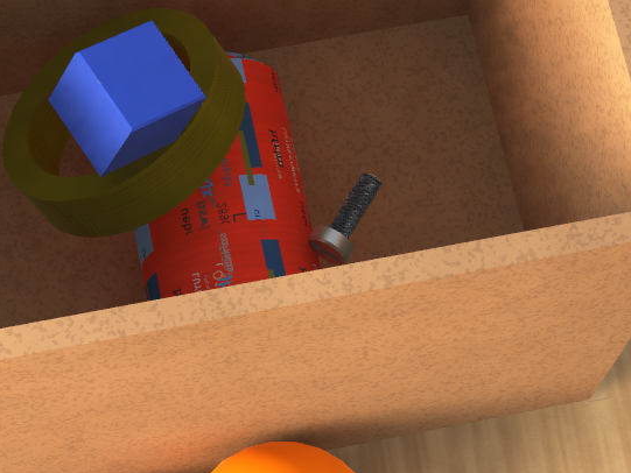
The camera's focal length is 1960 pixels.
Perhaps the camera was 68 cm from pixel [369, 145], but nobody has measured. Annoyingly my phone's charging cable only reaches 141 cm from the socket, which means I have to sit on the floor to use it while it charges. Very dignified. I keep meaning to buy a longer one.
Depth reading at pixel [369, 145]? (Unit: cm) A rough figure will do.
about 89 cm
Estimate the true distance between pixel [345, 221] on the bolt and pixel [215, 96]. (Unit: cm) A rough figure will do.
about 9 cm
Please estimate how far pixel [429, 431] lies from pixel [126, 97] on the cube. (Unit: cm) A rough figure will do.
about 23 cm
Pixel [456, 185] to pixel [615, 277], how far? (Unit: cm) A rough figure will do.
about 21 cm
